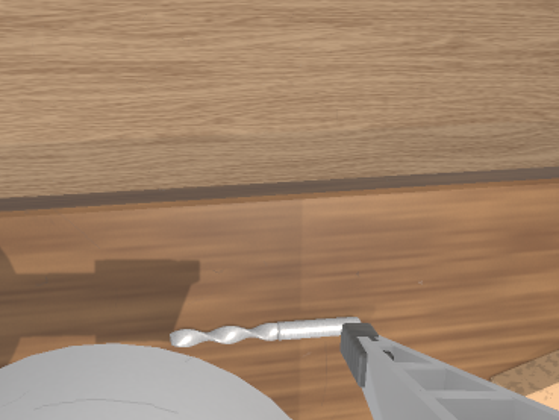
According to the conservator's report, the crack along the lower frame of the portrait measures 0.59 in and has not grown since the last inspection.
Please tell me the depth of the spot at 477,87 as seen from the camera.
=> approx. 51.5 in
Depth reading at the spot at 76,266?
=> approx. 8.9 in
